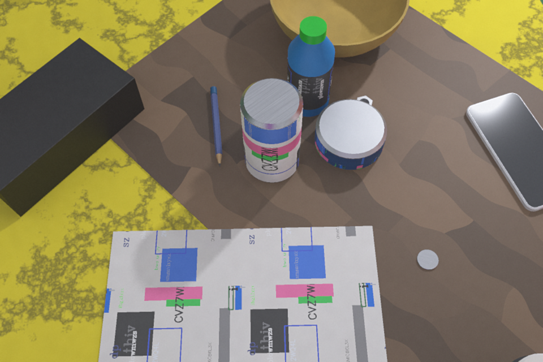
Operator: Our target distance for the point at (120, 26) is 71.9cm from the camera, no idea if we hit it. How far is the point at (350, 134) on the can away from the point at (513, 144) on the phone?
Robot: ~20.3cm
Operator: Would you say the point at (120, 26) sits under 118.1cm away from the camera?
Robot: Yes
